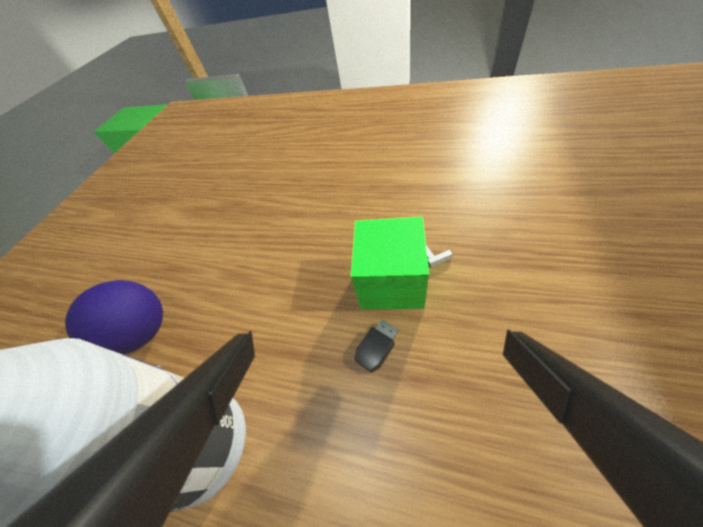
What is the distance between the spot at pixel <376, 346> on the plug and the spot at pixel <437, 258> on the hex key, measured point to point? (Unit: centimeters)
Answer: 8.8 cm
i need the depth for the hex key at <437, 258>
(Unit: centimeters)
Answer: 22.4 cm
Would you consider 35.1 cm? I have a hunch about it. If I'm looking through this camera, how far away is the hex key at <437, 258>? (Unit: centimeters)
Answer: 22.4 cm
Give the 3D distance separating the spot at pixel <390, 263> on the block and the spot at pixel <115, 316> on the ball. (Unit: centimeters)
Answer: 18.9 cm
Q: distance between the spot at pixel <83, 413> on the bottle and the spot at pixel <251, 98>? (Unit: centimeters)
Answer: 51 cm
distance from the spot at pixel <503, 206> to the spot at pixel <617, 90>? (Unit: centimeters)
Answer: 23.9 cm
